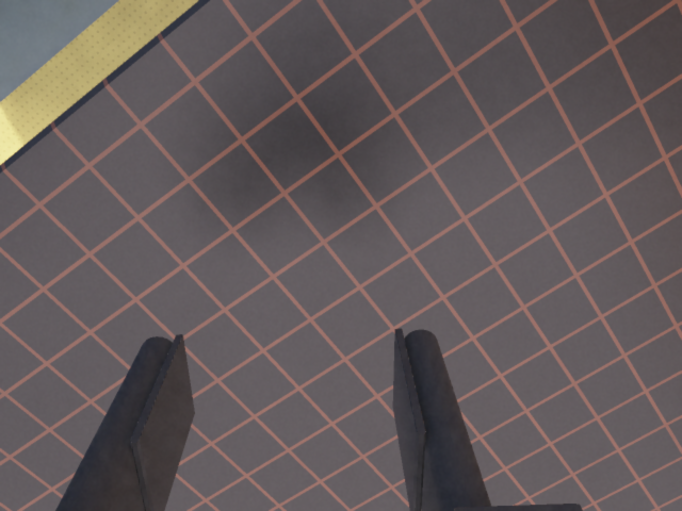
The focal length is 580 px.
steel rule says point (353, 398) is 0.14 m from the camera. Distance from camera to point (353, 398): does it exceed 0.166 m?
No.
